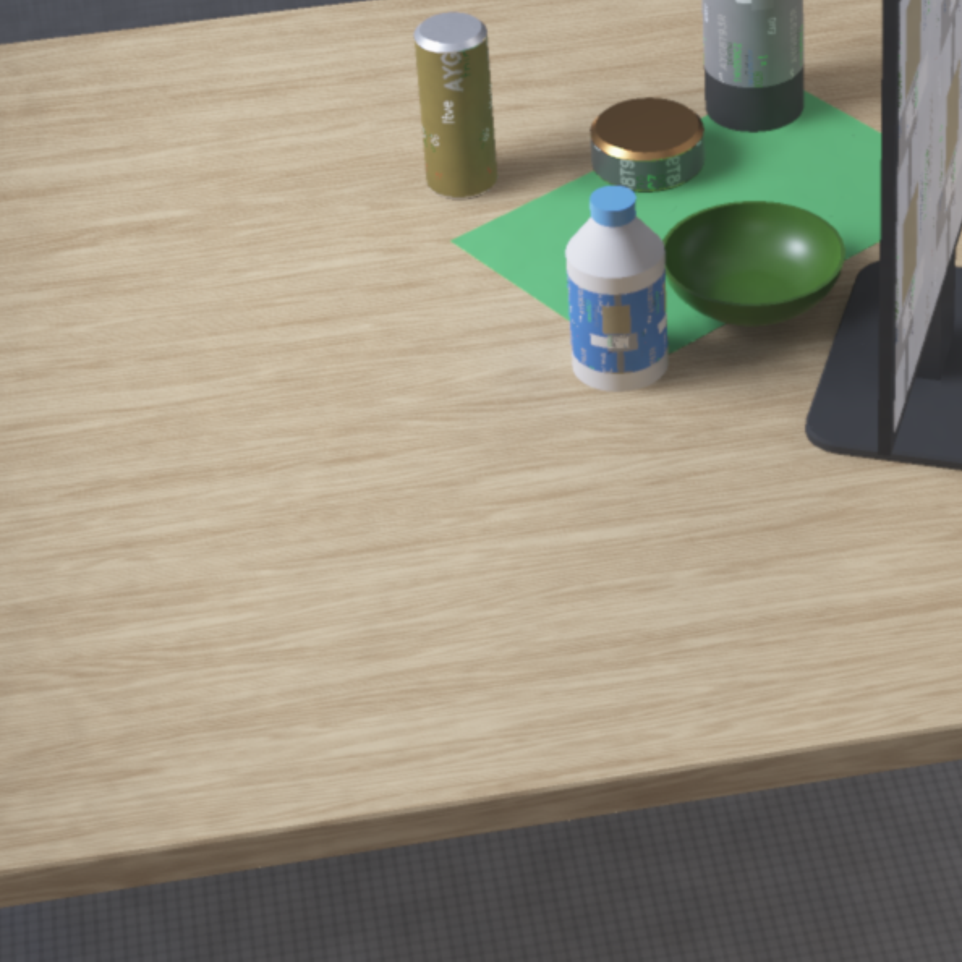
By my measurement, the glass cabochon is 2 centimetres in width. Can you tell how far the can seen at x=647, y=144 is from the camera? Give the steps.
True size ≈ 8.2 cm
Opposite edges: (591, 144), (703, 144)
Apparent size = 703 - 591 = 112 px
Focal length ≈ 3230 px
Depth = focal length × true size / apparent size = 3230 × 8.2 / 112 = 236.5 cm
